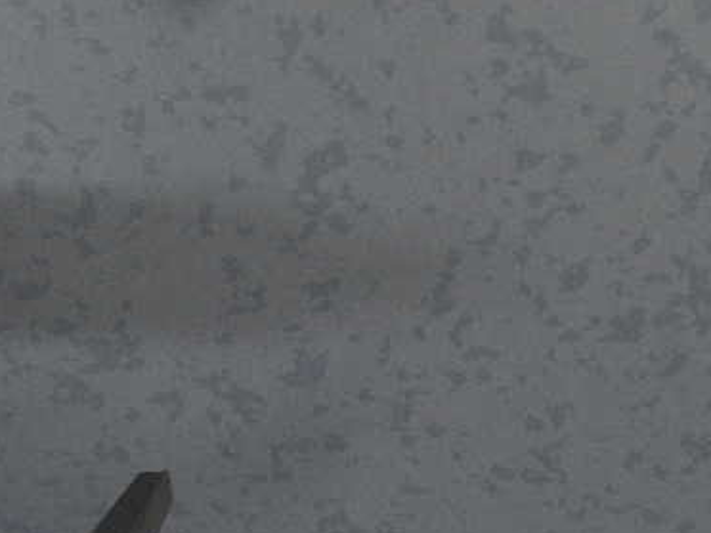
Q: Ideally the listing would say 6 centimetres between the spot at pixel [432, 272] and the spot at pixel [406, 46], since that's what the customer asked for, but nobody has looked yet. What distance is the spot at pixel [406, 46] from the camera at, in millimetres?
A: 234 millimeters
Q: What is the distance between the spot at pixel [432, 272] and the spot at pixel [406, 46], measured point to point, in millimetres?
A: 77 millimeters
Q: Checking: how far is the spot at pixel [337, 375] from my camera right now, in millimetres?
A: 293 millimeters
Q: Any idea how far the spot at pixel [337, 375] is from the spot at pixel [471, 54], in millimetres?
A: 125 millimeters
